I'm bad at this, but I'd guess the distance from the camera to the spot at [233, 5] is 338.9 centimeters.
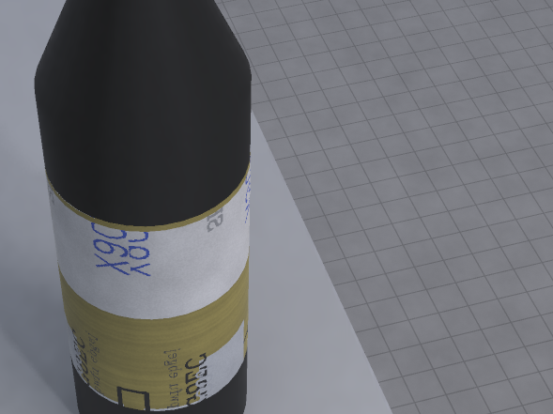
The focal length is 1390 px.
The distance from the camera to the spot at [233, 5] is 195 centimeters.
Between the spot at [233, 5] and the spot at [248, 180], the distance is 146.4 centimeters.
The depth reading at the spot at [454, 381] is 150.4 centimeters.
